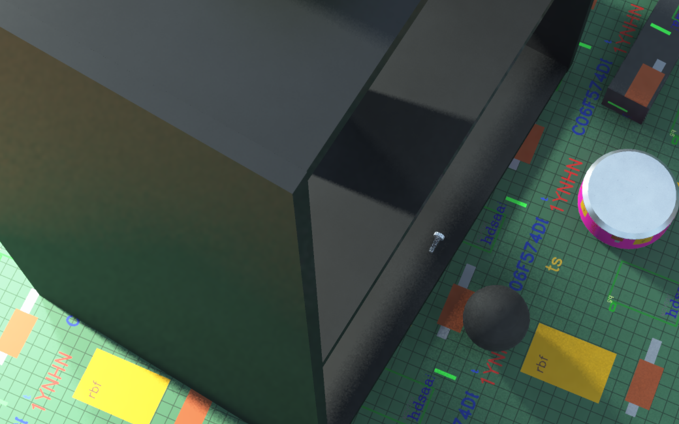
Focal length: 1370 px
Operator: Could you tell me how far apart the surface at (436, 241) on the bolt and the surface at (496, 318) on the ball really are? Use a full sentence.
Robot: The Euclidean distance from the surface at (436, 241) on the bolt to the surface at (496, 318) on the ball measures 0.101 m.
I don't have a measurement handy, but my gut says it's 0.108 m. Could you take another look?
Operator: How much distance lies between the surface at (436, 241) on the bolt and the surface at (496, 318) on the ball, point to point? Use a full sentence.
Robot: The direct distance between the surface at (436, 241) on the bolt and the surface at (496, 318) on the ball works out to 0.101 m.
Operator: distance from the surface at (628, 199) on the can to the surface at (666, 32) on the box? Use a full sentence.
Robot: Between the surface at (628, 199) on the can and the surface at (666, 32) on the box, the distance is 0.168 m.
